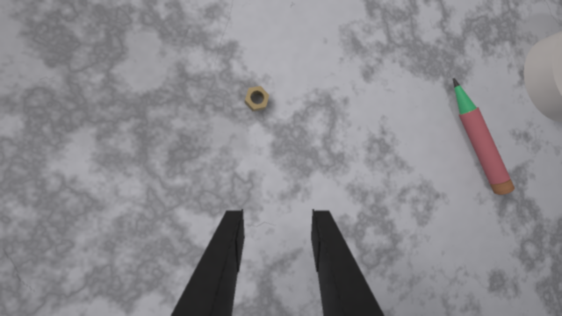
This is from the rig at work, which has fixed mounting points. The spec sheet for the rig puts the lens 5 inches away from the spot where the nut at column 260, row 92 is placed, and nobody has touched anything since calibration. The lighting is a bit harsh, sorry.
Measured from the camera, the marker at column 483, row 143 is 6 inches away.
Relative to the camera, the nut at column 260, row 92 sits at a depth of 5 inches.
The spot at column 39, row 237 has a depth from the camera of 4 inches.
